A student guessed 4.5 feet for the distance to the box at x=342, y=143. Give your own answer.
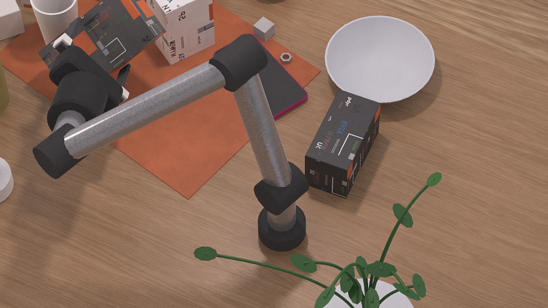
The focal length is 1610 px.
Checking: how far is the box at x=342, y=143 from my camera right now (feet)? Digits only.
7.6
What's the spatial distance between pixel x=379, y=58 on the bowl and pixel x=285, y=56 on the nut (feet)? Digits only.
0.5
